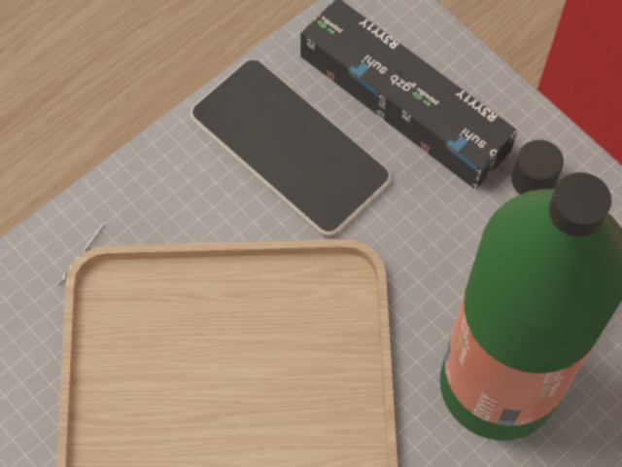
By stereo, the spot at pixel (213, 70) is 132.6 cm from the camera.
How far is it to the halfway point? 66.3 cm.
